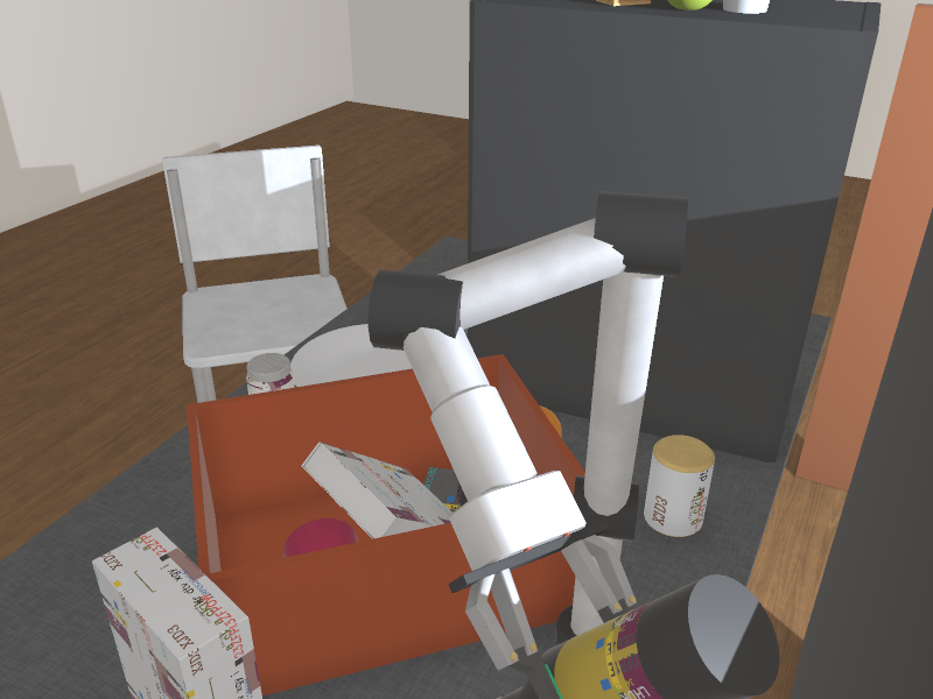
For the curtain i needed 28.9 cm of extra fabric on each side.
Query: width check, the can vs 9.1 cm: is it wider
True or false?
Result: false
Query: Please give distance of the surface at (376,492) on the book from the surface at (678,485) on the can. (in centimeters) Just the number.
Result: 37.3
